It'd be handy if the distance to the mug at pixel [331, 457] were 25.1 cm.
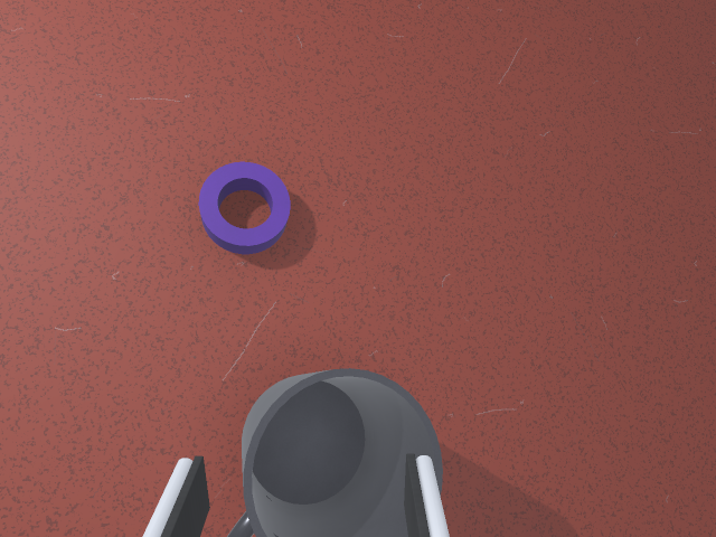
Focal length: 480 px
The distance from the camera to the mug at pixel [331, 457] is 27.6 cm.
